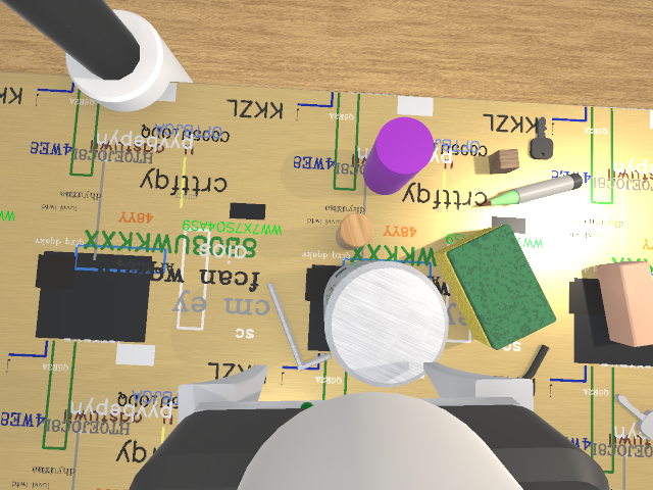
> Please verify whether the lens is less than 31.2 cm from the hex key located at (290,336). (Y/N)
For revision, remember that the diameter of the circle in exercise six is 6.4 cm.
Y.
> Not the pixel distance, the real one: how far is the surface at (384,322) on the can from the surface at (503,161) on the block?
Approximately 20.5 cm.
